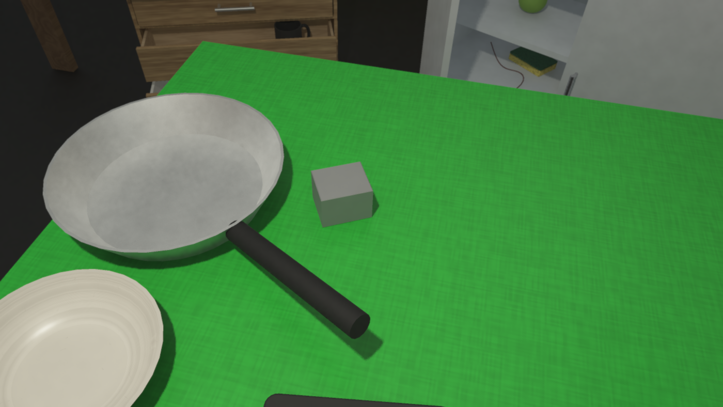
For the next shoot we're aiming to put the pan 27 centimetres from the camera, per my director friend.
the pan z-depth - 58.7 centimetres
